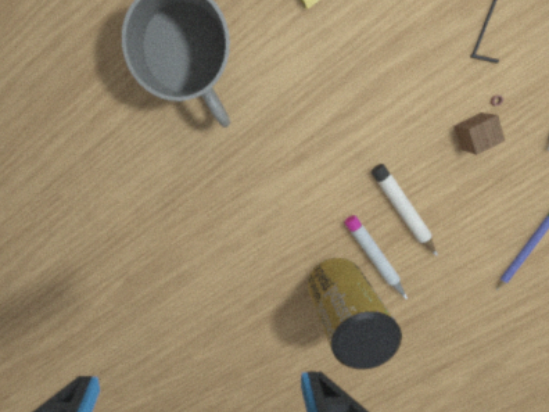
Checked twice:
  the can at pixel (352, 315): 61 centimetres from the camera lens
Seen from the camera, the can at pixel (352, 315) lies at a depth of 61 centimetres.
